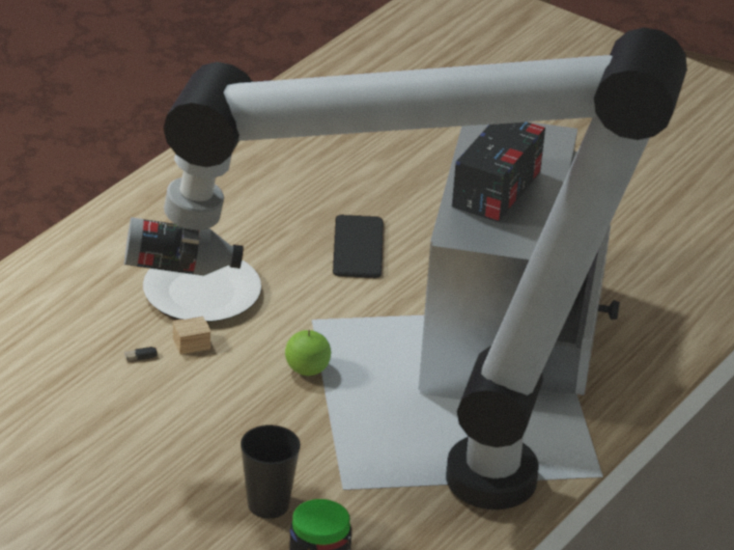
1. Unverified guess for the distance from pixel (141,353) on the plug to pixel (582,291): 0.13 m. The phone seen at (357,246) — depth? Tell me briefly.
I'd estimate 3.44 m.
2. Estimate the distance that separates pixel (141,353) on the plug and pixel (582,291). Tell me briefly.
Roughly 0.63 m.
